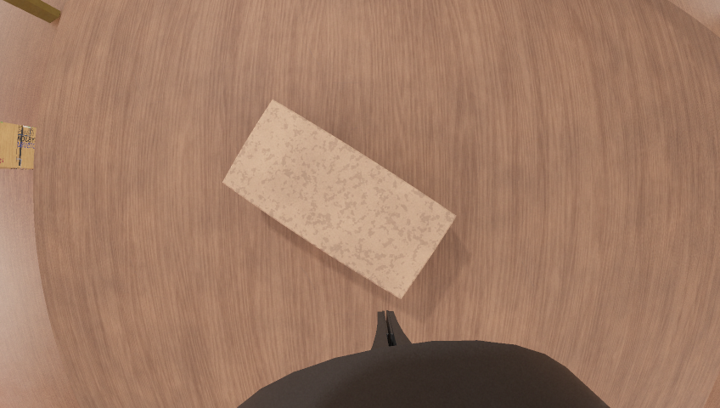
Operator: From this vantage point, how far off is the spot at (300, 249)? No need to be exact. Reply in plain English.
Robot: Maybe 20 centimetres.
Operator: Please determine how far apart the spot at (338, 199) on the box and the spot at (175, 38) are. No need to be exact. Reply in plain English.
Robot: My estimate is 20 centimetres.
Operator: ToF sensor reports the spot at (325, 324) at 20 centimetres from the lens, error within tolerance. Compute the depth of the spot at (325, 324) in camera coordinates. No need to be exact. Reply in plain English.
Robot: You said it's 20 centimetres.
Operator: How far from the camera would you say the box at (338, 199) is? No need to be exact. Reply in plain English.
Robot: It's 15 centimetres away.
